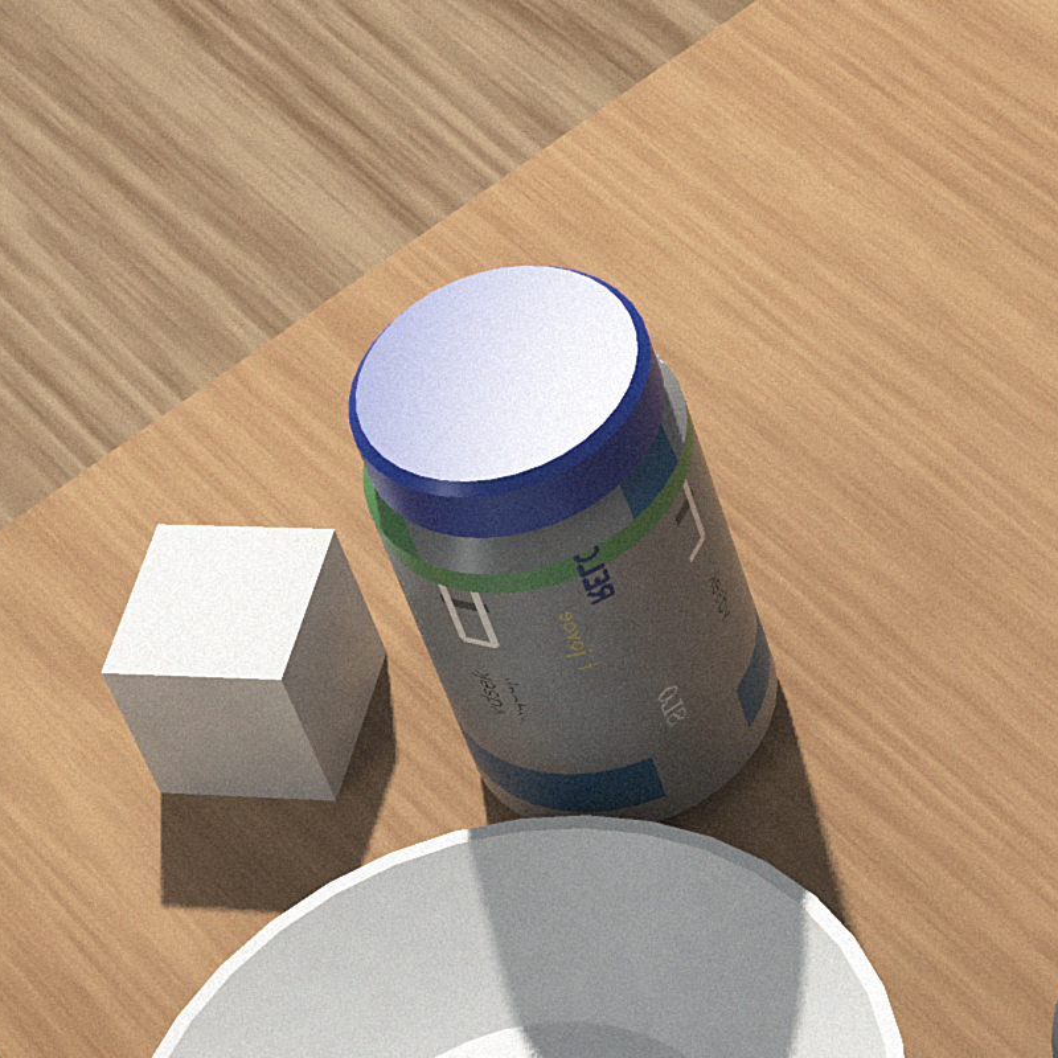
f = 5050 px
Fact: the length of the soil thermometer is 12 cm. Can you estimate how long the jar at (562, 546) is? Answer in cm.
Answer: 10.9
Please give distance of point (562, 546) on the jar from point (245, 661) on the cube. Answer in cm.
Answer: 9.1
